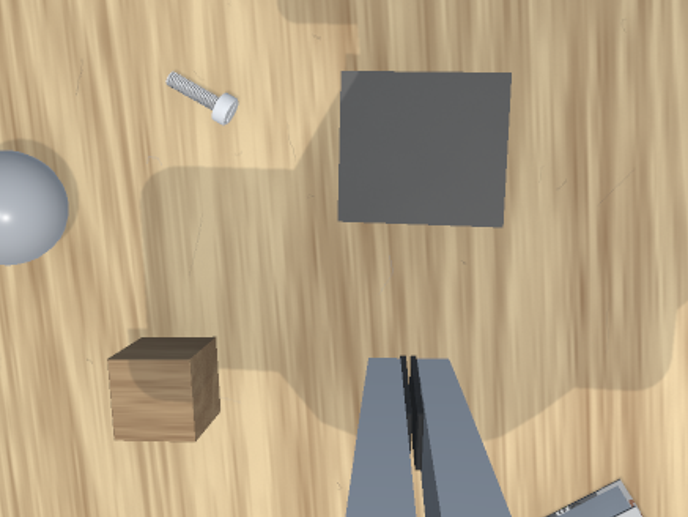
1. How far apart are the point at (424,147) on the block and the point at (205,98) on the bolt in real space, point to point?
about 0.095 m
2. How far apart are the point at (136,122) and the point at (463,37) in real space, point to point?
about 0.129 m
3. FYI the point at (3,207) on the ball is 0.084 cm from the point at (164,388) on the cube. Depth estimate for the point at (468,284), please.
about 0.261 m
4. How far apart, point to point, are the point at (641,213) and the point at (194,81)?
about 0.174 m
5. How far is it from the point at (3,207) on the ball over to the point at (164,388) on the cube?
0.084 cm can't be right. It looks like about 0.084 m.
